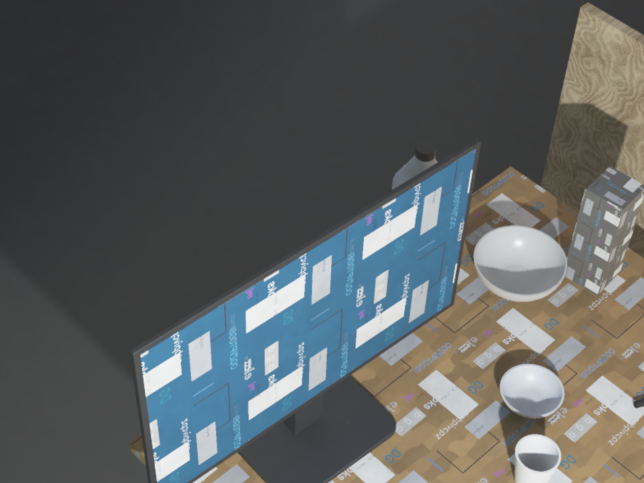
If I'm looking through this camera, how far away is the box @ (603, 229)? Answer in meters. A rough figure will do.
2 metres
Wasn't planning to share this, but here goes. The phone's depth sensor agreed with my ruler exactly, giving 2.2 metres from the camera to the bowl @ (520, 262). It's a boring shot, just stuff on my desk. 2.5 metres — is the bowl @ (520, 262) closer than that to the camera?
yep
